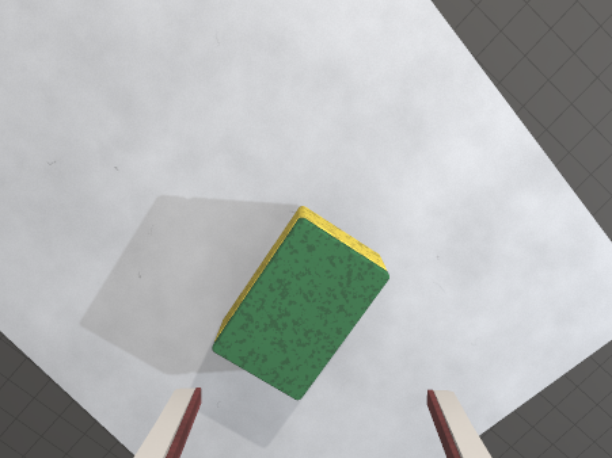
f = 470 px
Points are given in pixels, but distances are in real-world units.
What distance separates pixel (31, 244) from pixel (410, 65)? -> Roughly 252 millimeters.
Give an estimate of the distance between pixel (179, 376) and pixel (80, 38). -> Estimated: 215 millimeters.
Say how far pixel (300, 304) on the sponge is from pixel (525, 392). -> 174 millimeters
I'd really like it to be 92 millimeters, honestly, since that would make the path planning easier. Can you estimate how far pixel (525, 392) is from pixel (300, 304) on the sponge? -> roughly 174 millimeters
